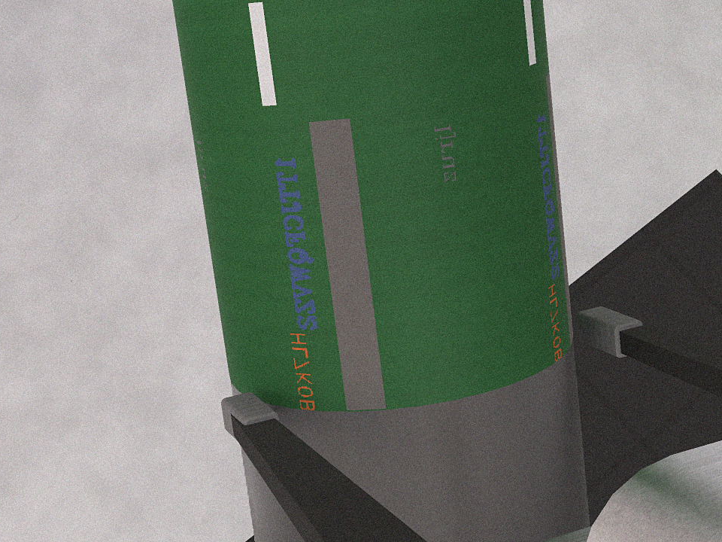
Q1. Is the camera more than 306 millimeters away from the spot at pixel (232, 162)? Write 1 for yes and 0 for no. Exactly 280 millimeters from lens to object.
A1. 0

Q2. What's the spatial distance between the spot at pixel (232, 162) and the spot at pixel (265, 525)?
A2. 80 millimeters

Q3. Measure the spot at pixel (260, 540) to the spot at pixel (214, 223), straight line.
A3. 71 millimeters

